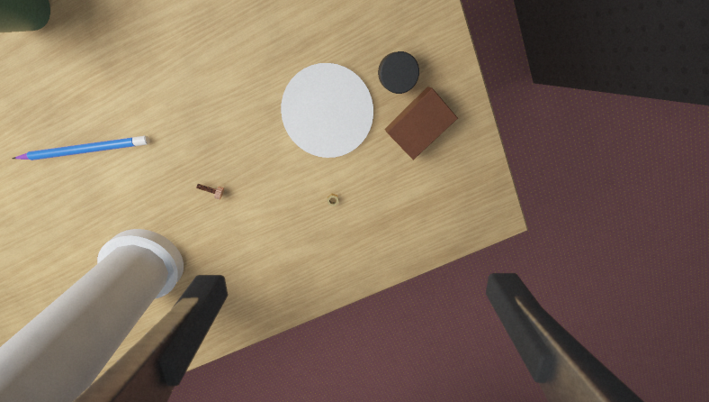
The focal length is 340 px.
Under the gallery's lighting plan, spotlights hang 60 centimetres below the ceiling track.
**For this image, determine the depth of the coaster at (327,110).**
approx. 36.3 centimetres

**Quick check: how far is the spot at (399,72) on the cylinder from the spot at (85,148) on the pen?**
approx. 33.2 centimetres

